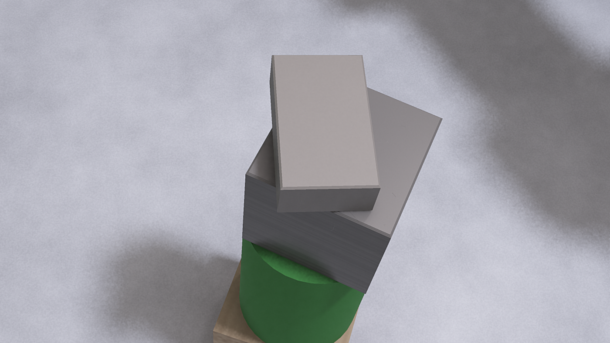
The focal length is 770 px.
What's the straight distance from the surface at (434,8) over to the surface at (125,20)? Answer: I get 17.7 cm.
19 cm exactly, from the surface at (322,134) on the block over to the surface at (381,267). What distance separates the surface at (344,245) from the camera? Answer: Depth: 21 cm.
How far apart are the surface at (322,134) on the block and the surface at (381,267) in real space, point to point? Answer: I get 19 cm.
